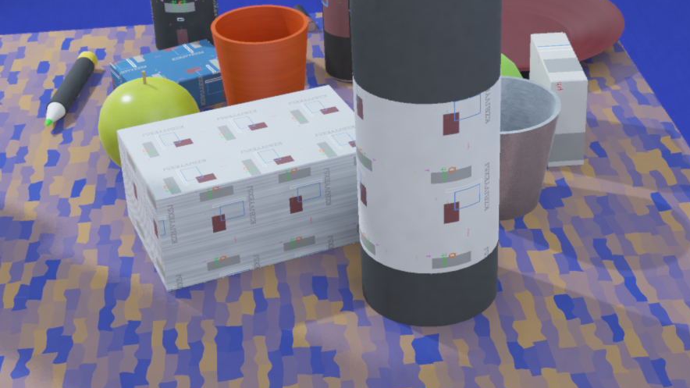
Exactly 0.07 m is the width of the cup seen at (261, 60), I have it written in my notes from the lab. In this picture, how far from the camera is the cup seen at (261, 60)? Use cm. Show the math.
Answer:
Real span ≈ 7.0 cm (given)
Endpoints: (217, 60), (307, 41)
Span in pixels = sqrt((307 - 217)^2 + (60 - 41)^2) = 92 px
Focal length ≈ 1330 px
Distance from the camera = focal length * real span / span in pixels = 1330 * 7.0 / 92 = 101.2 cm
